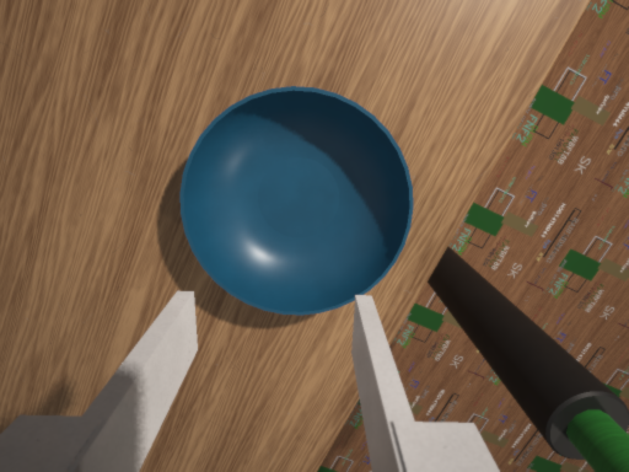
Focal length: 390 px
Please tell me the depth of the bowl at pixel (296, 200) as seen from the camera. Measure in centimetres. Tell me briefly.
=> Roughly 35.4 centimetres.
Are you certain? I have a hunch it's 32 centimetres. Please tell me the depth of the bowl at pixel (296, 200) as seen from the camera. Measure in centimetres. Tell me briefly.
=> About 35.4 centimetres from the camera.
